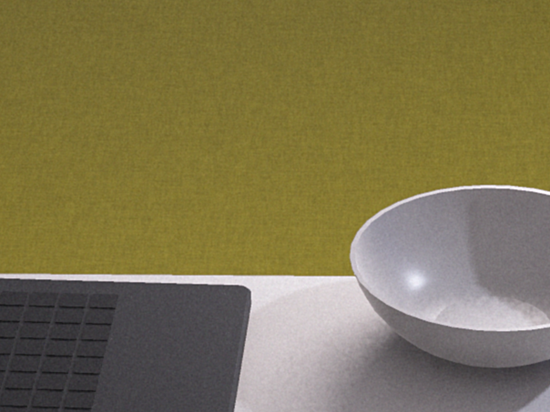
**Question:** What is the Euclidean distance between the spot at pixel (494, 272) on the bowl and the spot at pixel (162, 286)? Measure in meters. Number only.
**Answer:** 0.21

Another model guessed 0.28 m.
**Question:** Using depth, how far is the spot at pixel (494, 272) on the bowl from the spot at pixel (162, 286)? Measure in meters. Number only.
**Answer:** 0.21

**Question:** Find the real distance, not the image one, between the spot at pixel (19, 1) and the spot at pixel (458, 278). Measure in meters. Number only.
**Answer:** 2.01

